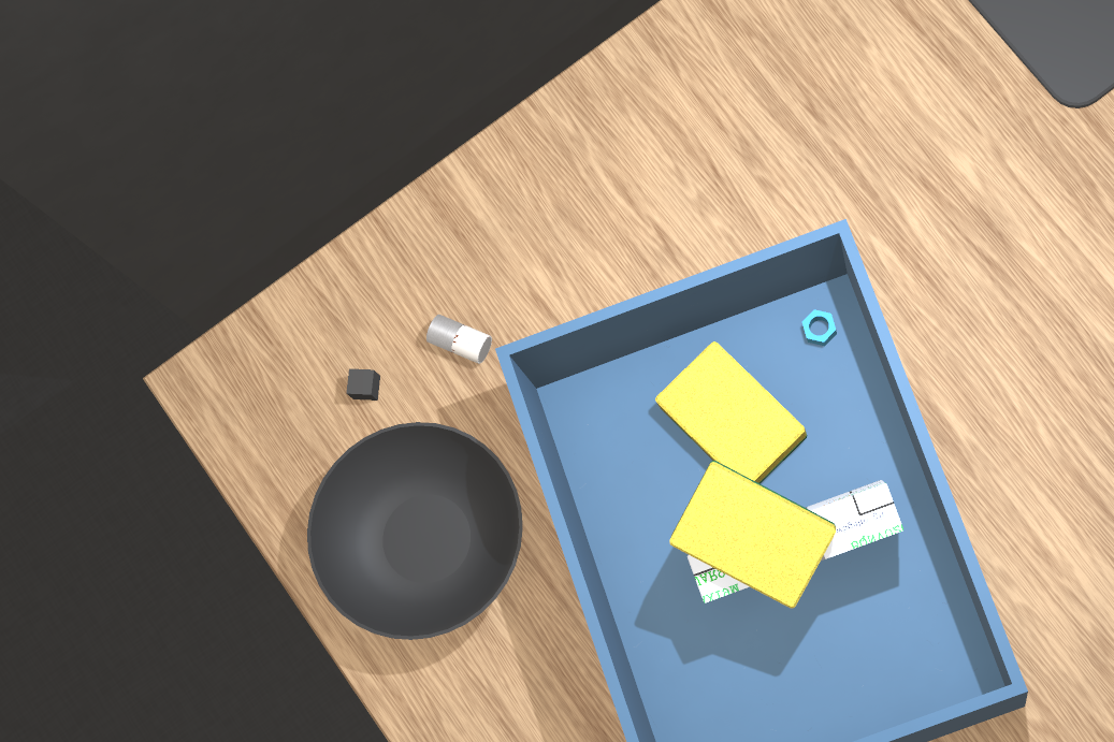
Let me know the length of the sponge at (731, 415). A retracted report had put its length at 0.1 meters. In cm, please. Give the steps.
Distance from the camera ≈ 188.5 cm
Opposite edges: (684, 369), (779, 464)
Size in the image = sqrt((779 - 684)^2 + (464 - 369)^2) = 134 px
Focal length ≈ 2280 px
True size = distance from the camera * size in the image / focal length = 188.5 * 134 / 2280 = 11.1 cm
